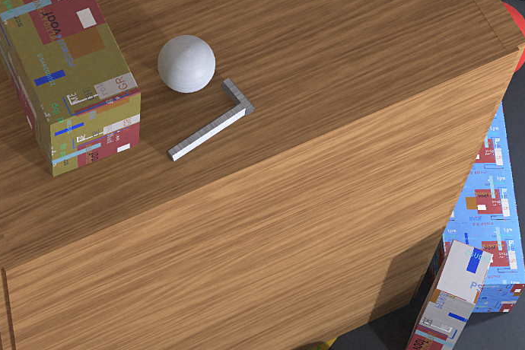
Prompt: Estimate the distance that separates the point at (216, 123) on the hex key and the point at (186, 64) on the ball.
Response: 4.7cm.

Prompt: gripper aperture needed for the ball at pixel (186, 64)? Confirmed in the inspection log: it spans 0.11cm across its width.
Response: It looks closer to 3.9cm, so I'd double-check that 0.11cm.

